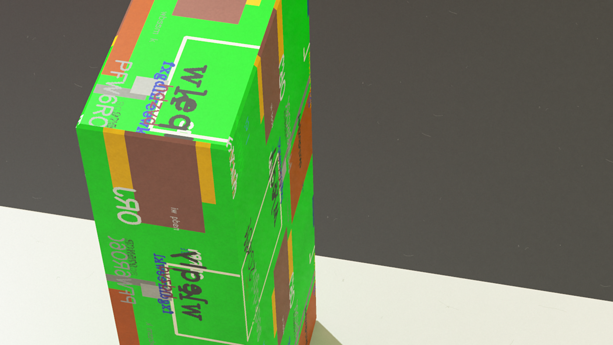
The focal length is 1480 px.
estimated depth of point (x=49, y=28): 162.9 cm.
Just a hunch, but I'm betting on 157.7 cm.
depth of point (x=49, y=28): 162.9 cm.
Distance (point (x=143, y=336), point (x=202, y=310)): 2.5 cm.
